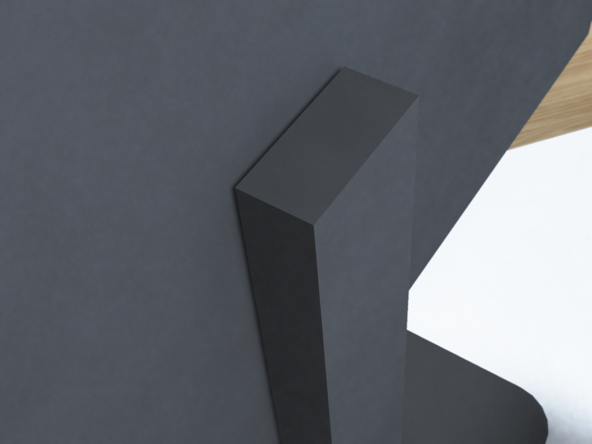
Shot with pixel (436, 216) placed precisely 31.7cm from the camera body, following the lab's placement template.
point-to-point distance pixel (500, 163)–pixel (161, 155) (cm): 32.7
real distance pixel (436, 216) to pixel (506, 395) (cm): 9.6
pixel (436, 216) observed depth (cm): 31.7
